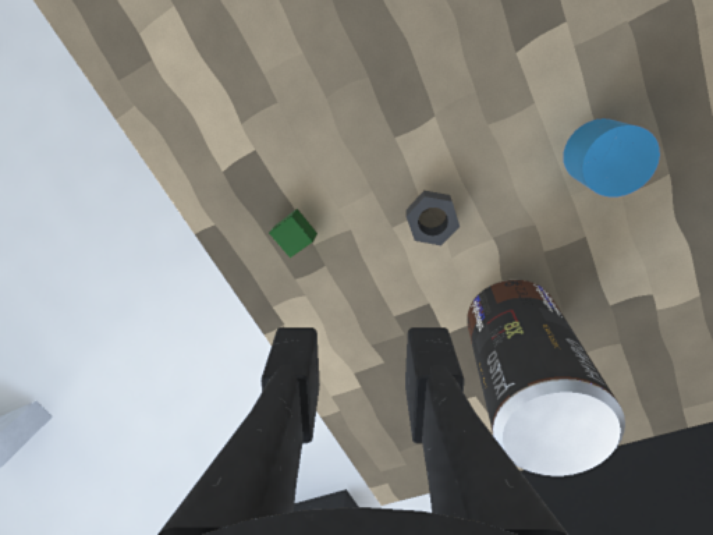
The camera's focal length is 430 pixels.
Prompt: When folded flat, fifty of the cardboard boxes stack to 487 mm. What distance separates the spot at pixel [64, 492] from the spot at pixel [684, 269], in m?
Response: From the spot at pixel [64, 492] to the spot at pixel [684, 269] it is 2.023 meters.

